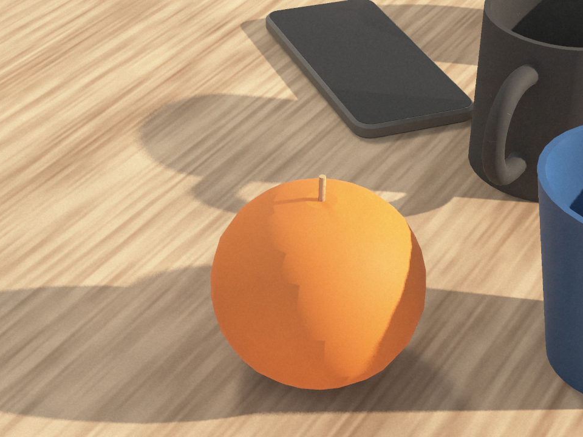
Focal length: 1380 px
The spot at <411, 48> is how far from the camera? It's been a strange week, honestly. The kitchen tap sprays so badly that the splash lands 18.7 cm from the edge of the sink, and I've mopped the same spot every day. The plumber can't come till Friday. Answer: 75.4 cm
